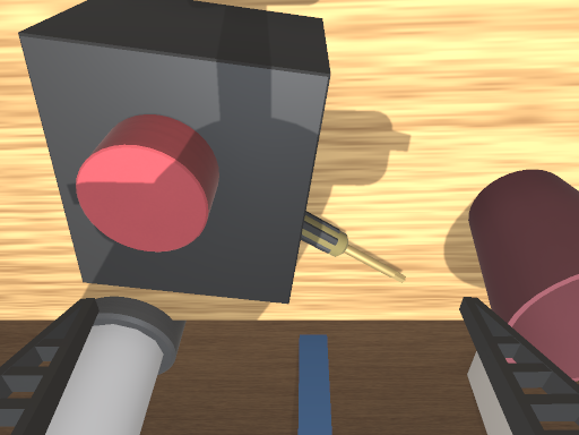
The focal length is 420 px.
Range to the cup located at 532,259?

196 mm

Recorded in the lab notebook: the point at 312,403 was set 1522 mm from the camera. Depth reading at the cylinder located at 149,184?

138 mm

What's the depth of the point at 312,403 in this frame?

1522 mm

